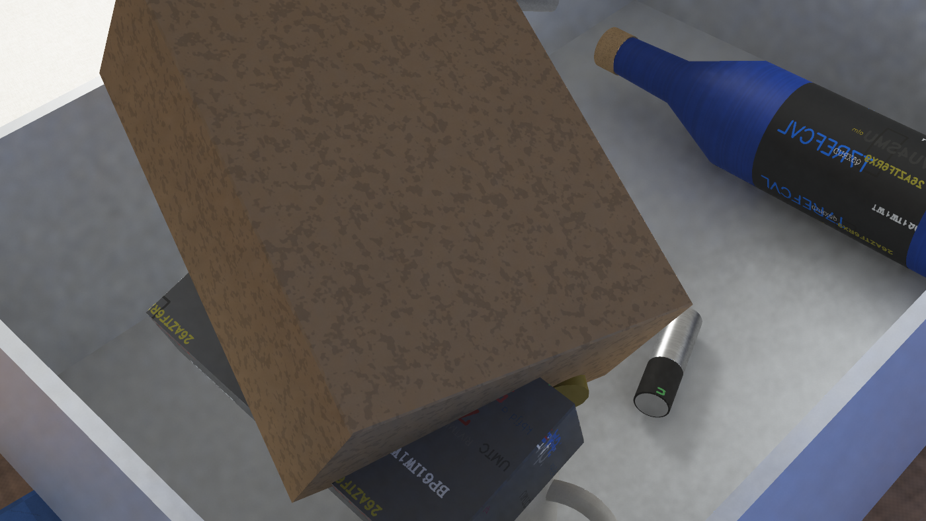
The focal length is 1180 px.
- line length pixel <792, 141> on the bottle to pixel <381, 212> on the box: 37 centimetres.
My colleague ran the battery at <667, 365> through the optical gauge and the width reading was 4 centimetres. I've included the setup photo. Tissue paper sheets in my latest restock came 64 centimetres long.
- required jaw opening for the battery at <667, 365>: 4 centimetres.
